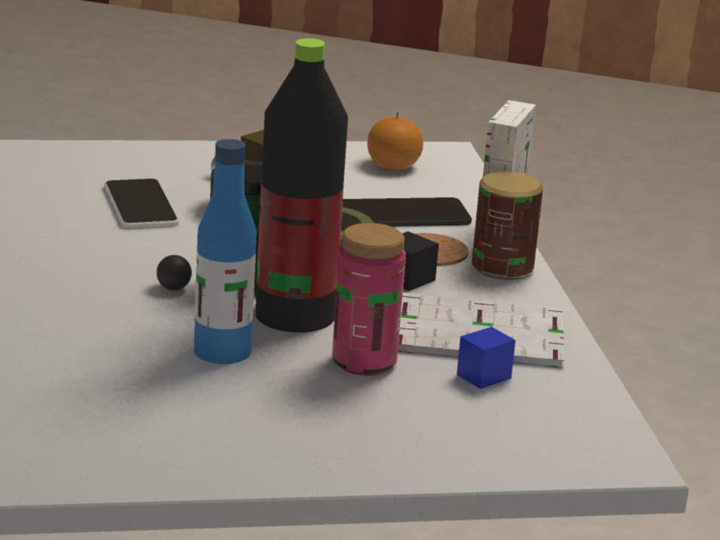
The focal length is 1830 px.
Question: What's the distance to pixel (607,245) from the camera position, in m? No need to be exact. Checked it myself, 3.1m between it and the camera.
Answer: 3.1

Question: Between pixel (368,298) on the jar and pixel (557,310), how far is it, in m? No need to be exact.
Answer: 0.2

